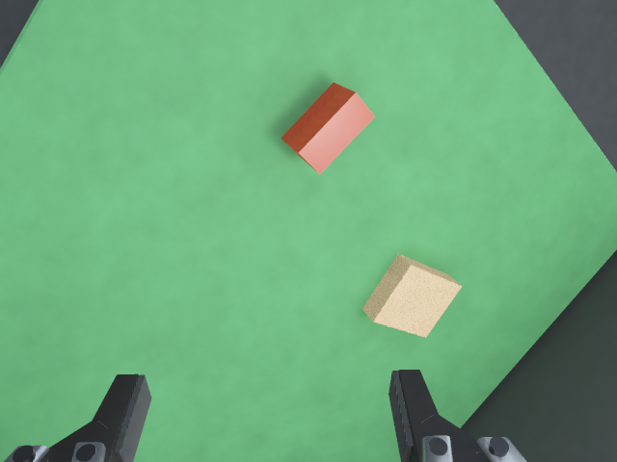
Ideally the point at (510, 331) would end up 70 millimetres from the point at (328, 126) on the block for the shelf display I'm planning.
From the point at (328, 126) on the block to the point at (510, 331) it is 448 millimetres.
